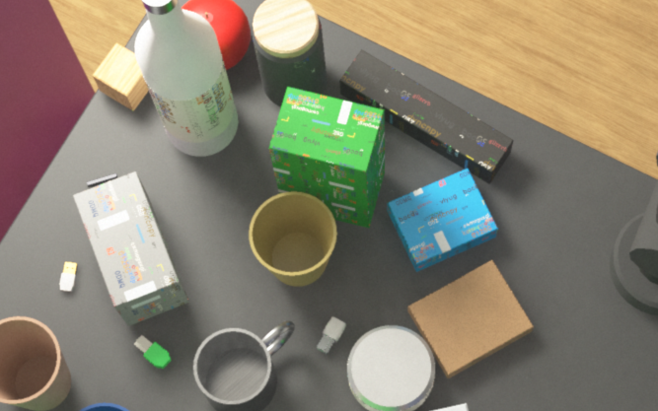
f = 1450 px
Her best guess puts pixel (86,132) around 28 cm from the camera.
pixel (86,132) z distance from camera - 152 cm
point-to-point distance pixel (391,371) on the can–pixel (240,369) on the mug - 15 cm
